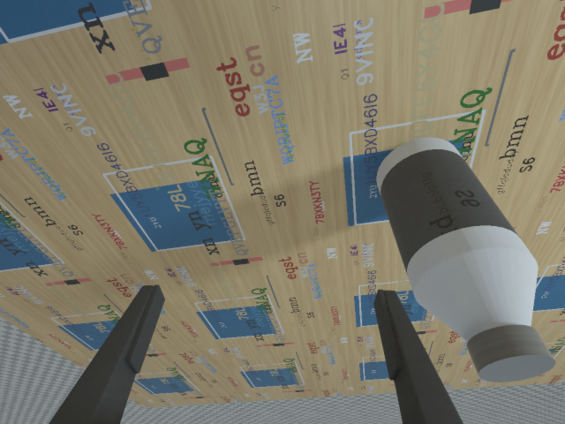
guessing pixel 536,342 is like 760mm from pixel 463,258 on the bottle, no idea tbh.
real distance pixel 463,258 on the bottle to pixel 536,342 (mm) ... 42
